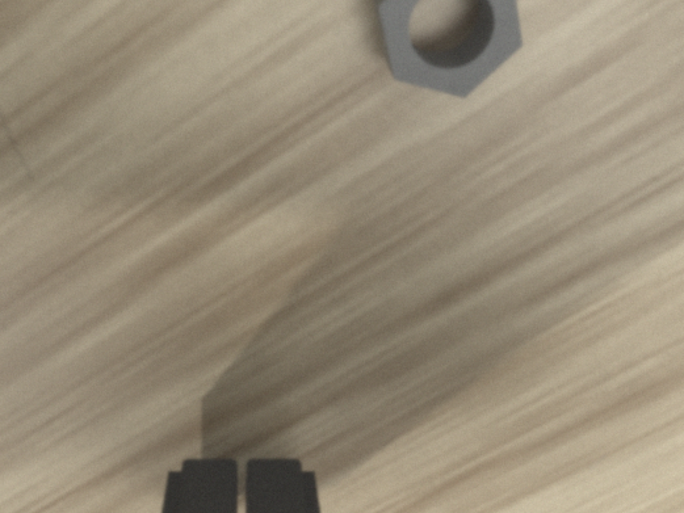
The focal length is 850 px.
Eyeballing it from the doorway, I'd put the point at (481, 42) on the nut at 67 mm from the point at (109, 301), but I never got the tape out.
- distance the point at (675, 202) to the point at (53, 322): 75 mm
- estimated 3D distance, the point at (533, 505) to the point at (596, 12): 68 mm
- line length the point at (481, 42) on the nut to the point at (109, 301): 52 mm
